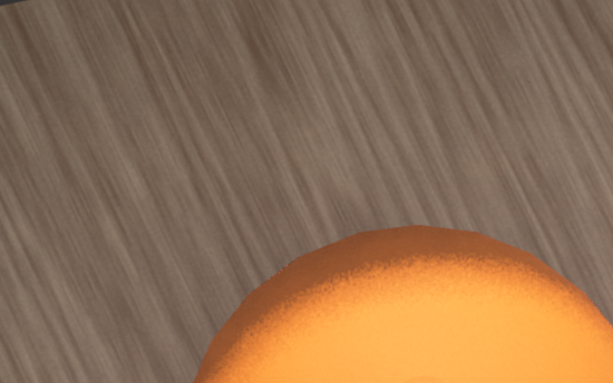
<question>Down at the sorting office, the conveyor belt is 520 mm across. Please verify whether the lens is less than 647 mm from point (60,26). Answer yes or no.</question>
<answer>No.</answer>
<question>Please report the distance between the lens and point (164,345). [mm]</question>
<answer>Around 934 mm.</answer>
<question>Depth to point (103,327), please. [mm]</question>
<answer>Around 935 mm.</answer>
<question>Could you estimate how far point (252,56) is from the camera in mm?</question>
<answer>Around 949 mm.</answer>
